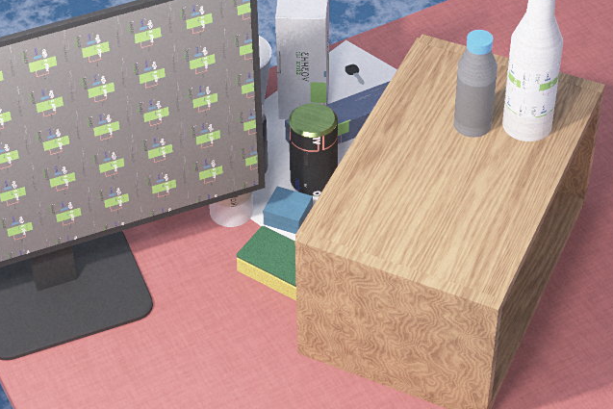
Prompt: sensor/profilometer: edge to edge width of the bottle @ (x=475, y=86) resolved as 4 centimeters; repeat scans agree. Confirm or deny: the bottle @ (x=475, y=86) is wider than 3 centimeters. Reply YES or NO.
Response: YES.

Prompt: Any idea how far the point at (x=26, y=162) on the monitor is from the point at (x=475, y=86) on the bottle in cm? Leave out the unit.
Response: 49

